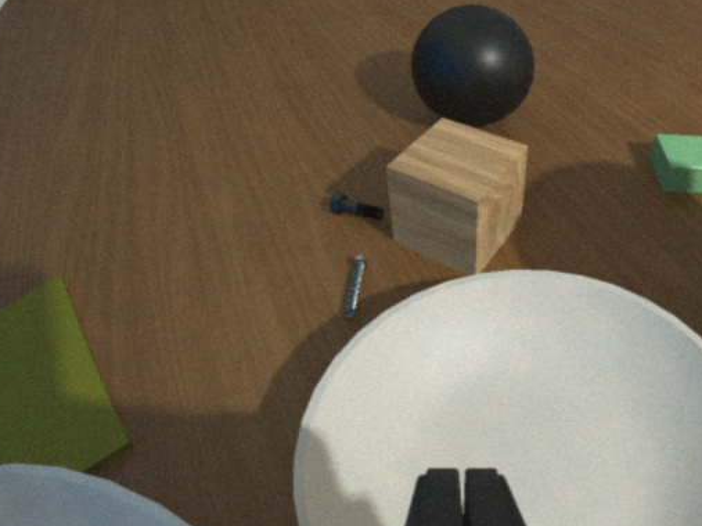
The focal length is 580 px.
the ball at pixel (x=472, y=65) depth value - 26.2 centimeters
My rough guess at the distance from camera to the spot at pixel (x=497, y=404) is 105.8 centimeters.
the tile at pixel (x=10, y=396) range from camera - 21.6 centimeters
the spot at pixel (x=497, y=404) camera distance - 18.8 centimeters
